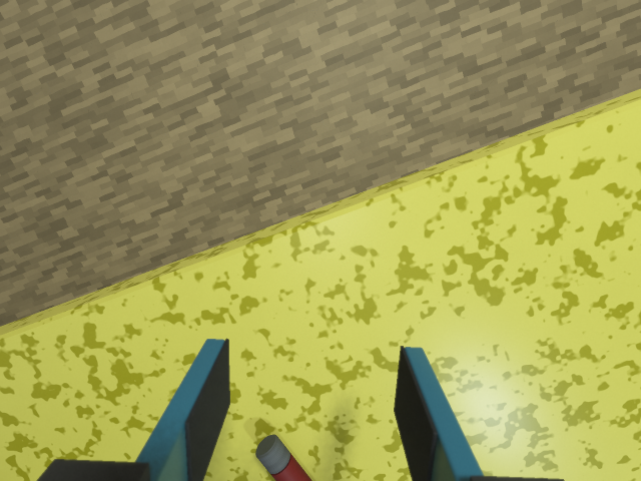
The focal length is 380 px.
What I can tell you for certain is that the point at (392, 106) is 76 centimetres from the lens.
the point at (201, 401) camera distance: 8.6 centimetres
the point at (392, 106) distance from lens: 76 centimetres
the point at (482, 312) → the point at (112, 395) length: 18.6 centimetres
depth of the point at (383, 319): 18 centimetres
